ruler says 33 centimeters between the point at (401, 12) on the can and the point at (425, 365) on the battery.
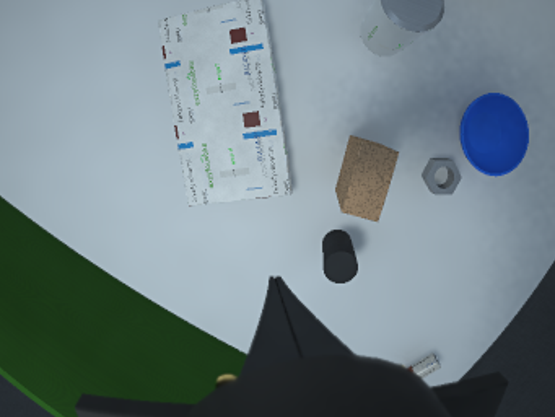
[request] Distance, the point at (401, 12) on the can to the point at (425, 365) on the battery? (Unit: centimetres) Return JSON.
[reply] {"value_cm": 33}
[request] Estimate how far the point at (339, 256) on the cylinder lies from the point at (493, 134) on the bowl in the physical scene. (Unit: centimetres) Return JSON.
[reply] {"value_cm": 18.4}
